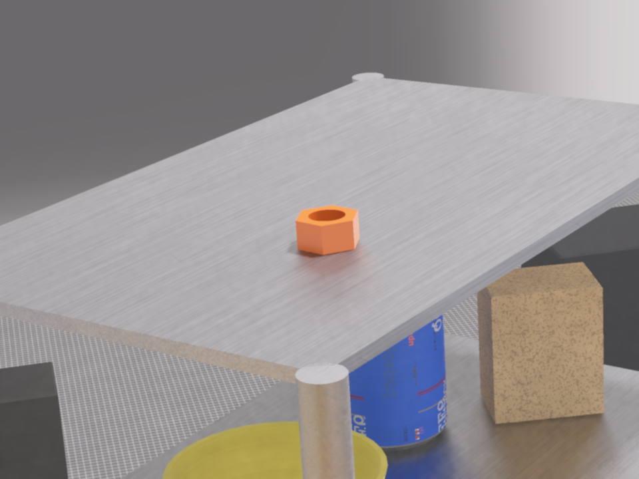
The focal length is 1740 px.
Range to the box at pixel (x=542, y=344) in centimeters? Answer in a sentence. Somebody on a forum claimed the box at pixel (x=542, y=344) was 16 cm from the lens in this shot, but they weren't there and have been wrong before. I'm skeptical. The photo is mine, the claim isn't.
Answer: The camera is separated from the box at pixel (x=542, y=344) by 95.2 cm.
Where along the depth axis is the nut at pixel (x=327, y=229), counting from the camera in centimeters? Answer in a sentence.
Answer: The camera is separated from the nut at pixel (x=327, y=229) by 75.9 cm.
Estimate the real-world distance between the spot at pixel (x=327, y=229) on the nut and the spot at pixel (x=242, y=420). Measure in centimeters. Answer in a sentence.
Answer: Between the spot at pixel (x=327, y=229) on the nut and the spot at pixel (x=242, y=420), the distance is 26.1 cm.
